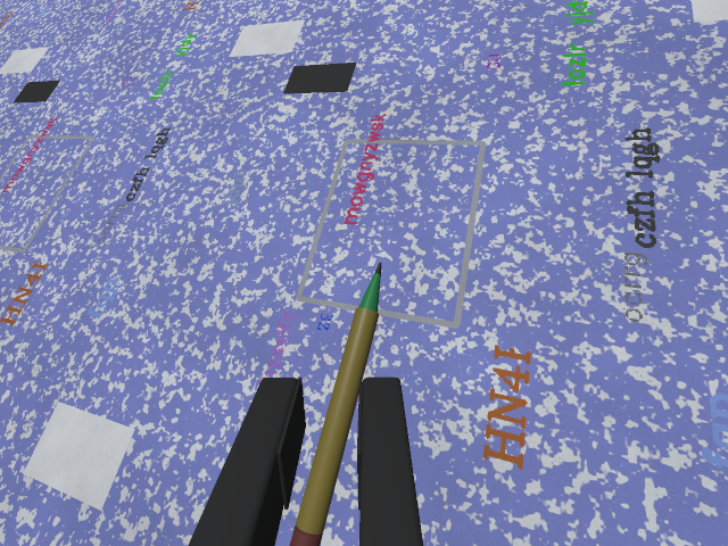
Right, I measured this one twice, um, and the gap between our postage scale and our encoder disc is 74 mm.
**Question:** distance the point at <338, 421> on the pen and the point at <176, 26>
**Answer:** 336 mm

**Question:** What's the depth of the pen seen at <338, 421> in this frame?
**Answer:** 126 mm

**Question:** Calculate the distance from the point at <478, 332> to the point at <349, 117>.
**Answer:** 139 mm

